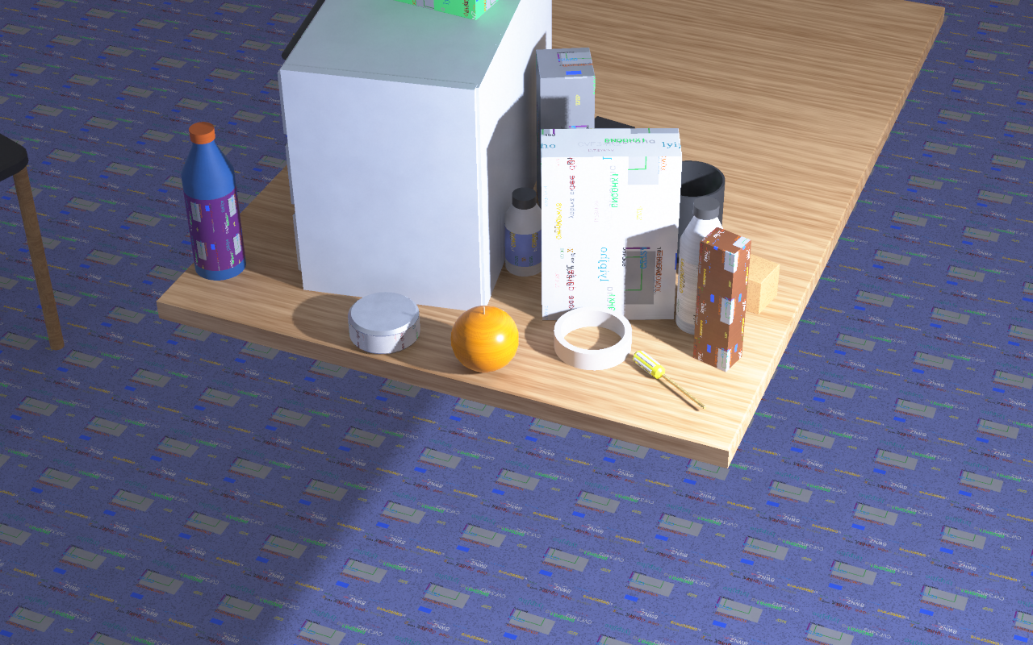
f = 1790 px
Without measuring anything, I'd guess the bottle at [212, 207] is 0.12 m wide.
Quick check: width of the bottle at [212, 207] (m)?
Approximately 0.06 m.

